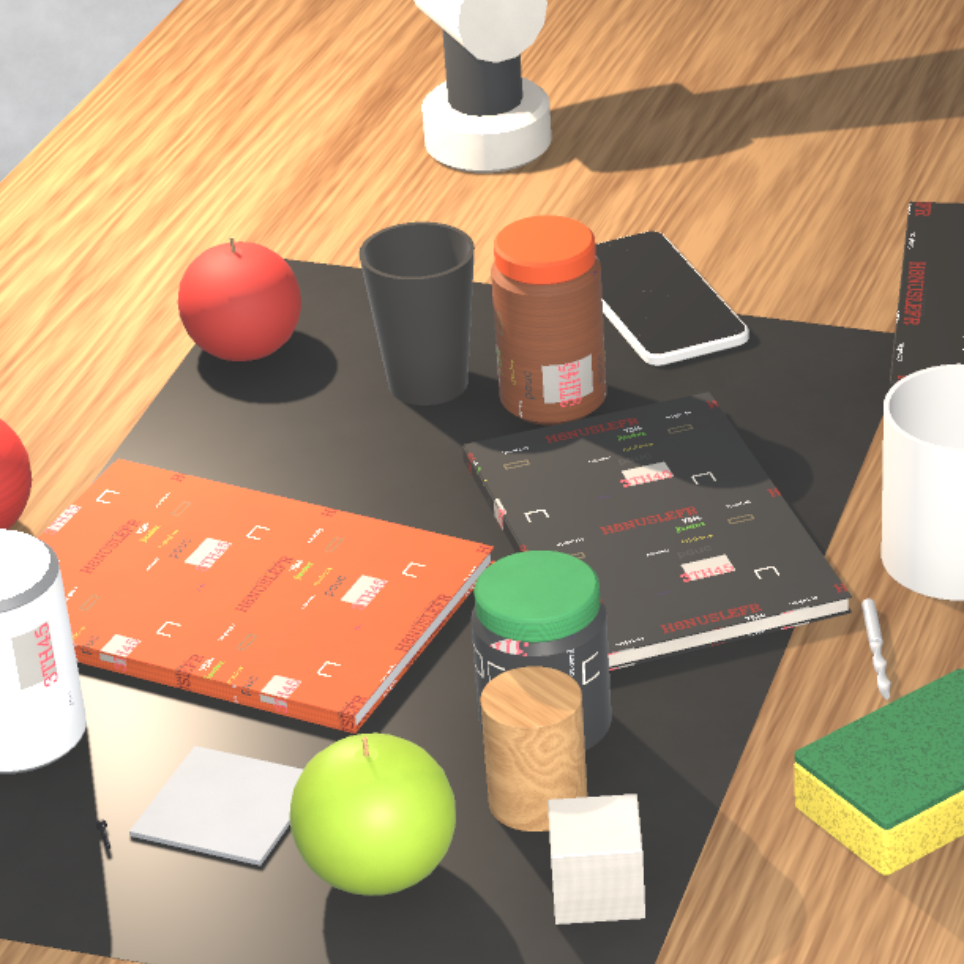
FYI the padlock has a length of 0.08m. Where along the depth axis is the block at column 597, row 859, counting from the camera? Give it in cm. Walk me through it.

Real span ≈ 6.1 cm
Edge pixels: (593, 796), (601, 921)
Span in pixels = √((601 - 593)² + (921 - 796)²) = 125 px
Focal length ≈ 3250 px
Depth = focal length × real span / span in pixels = 3250 × 6.1 / 125 = 158.6 cm
